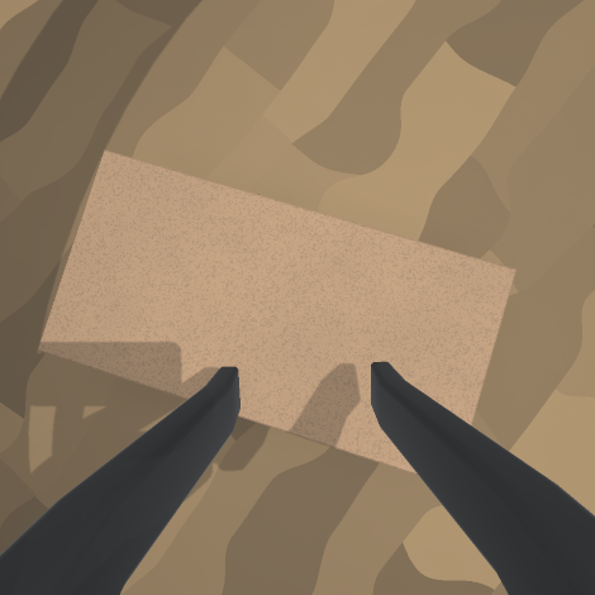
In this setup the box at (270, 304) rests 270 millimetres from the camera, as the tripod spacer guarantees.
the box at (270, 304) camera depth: 270 millimetres
